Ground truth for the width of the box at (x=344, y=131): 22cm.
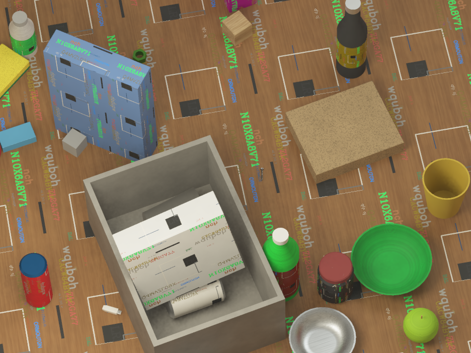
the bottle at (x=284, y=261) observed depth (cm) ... 554
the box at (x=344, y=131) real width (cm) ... 22
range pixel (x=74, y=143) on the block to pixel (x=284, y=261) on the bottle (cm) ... 62
